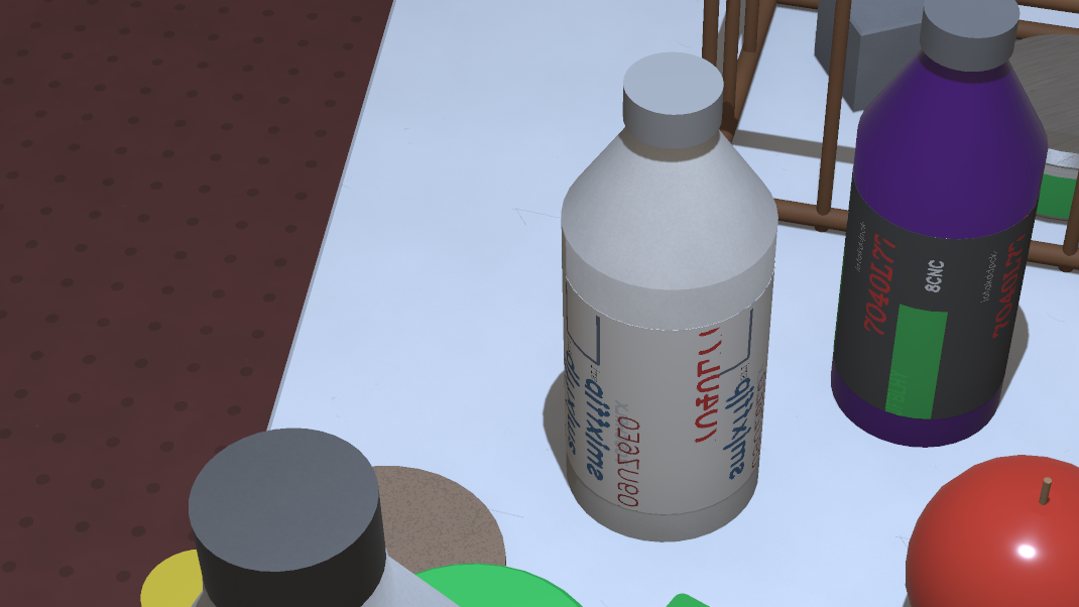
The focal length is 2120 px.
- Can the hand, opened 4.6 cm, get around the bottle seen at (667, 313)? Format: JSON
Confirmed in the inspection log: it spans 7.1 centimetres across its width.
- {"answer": false}
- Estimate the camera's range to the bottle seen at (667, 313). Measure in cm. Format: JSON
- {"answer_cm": 69.8}
